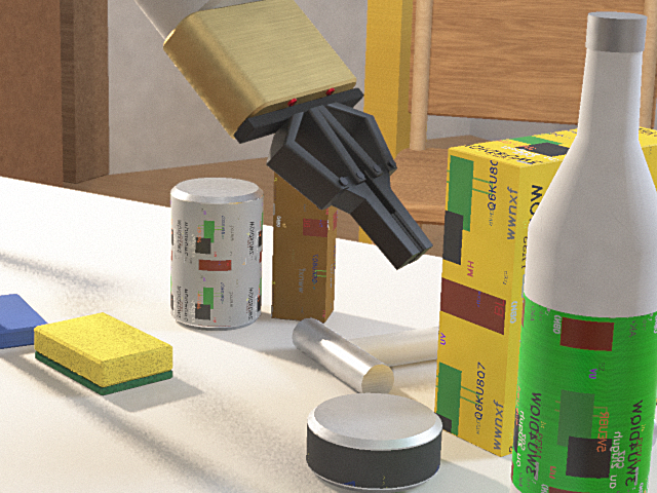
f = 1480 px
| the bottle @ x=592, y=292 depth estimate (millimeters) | 764 |
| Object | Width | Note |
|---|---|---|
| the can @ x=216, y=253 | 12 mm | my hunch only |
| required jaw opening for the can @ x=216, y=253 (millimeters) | 73 |
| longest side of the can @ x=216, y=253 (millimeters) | 124 |
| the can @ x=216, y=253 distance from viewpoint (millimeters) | 1161 |
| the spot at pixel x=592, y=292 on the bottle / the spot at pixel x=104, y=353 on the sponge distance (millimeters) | 415 |
